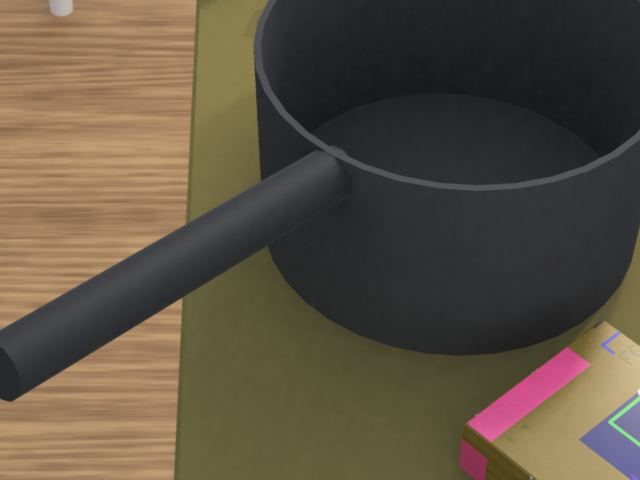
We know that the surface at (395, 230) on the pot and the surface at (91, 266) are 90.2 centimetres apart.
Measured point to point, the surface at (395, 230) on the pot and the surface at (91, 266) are 90.2 centimetres apart.
